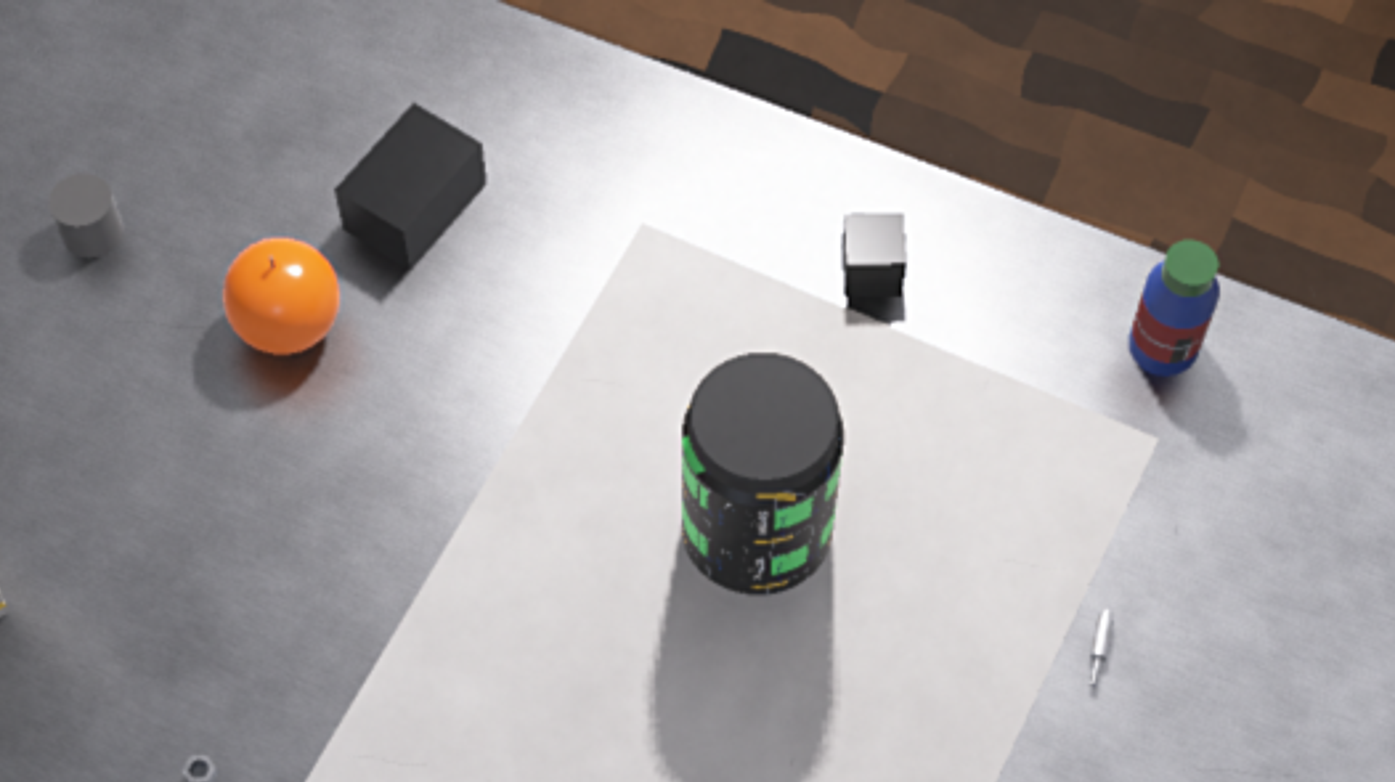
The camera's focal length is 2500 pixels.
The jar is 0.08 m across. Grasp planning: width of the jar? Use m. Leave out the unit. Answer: 0.08
